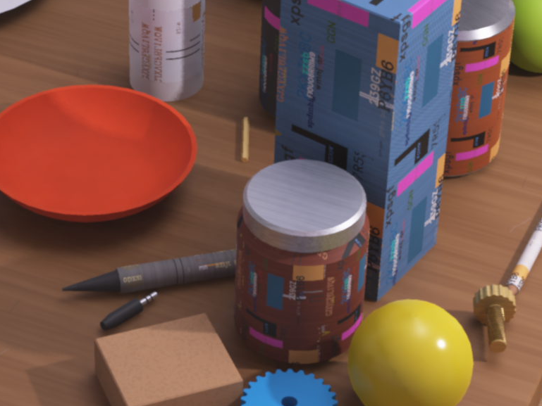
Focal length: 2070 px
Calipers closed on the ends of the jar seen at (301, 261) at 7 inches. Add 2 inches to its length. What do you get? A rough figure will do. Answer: 9 inches.
